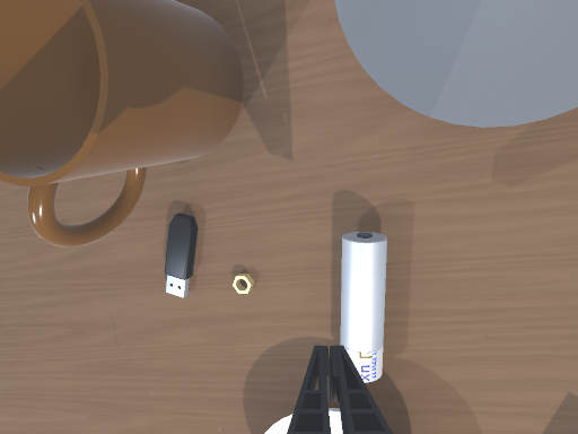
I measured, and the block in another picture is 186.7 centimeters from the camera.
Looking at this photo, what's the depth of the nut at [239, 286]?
25.9 centimeters
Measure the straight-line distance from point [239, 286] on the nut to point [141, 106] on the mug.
12.4 centimeters
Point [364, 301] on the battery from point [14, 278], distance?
24.4 centimeters
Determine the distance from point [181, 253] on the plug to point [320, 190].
8.6 centimeters
